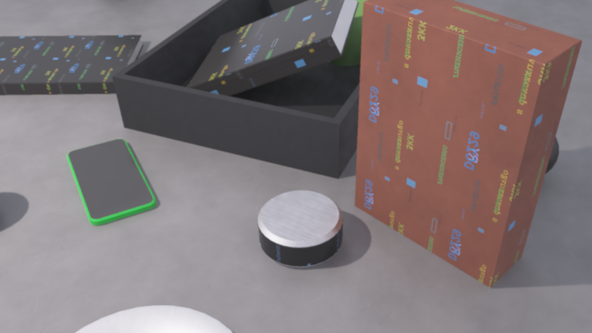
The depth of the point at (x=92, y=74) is 887 mm.
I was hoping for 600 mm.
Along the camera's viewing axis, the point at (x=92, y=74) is 887 mm out.
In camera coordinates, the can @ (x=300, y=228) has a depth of 582 mm.
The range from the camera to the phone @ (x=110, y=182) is 695 mm.
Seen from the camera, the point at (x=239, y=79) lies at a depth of 790 mm.
